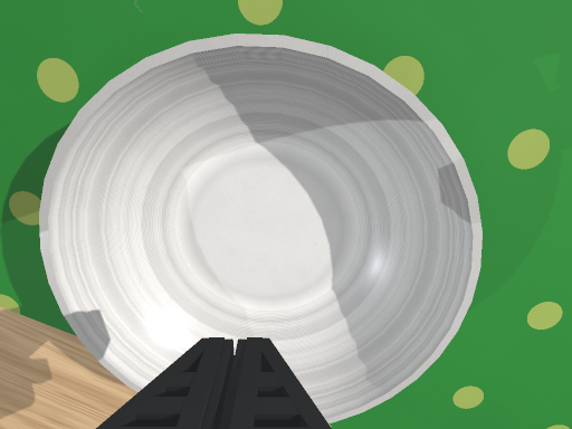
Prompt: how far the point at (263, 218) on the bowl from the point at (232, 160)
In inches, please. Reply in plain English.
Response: ~1.1 in

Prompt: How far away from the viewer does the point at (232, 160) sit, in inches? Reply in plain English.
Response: I'd say 5.6 in.

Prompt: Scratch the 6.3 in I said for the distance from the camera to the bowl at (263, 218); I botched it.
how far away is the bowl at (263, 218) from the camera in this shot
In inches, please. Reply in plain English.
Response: That's 5.9 in.

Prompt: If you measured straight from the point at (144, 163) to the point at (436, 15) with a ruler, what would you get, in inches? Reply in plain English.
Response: My estimate is 4.7 in.

